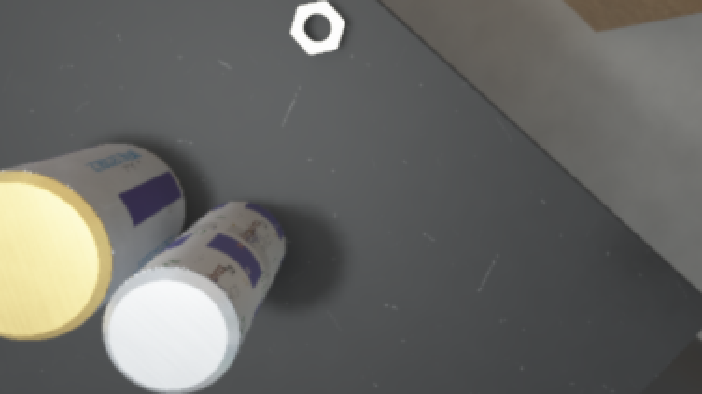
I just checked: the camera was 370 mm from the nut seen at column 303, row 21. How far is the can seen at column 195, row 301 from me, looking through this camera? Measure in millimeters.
~267 mm
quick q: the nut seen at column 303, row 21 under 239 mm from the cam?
no
